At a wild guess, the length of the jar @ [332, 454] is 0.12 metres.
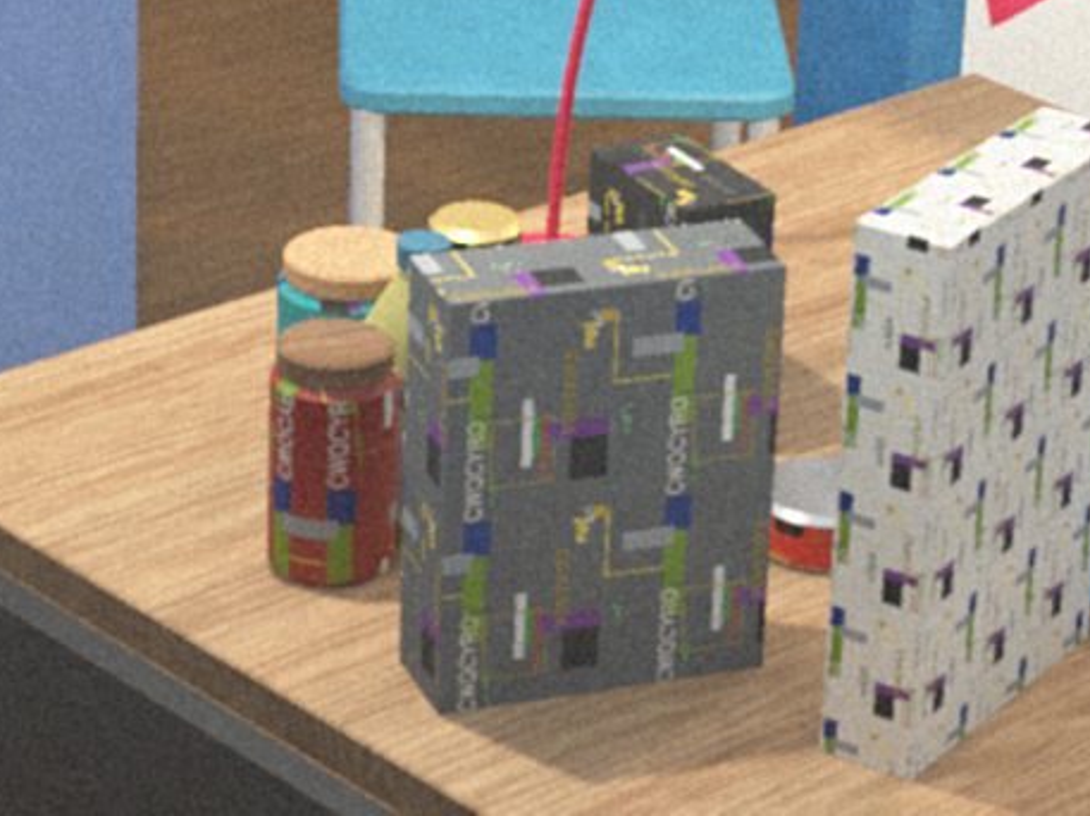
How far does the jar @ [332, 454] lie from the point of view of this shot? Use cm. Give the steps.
Real size ≈ 14.4 cm
Endpoints: (329, 588), (336, 318)
Size in the image = √((336 - 329)² + (588 - 318)²) = 270 px
Focal length ≈ 4770 px
Depth = focal length · real size / size in the image = 4770 · 14.4 / 270 = 254.4 cm
